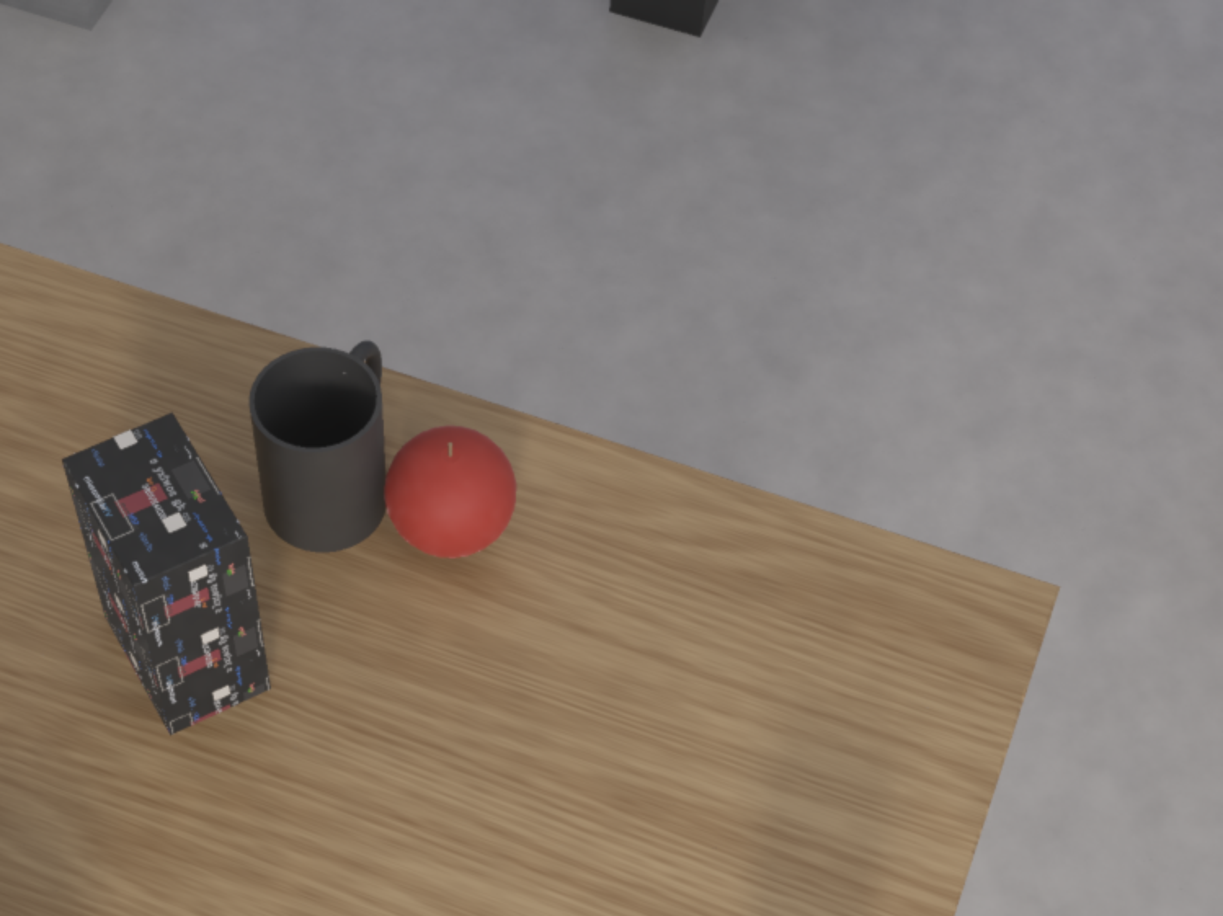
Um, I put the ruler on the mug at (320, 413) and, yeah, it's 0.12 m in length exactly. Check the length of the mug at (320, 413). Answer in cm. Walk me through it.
Physical size = 12.0 cm (your figure)
There's nothing to calculate: the length is 12.0 cm.
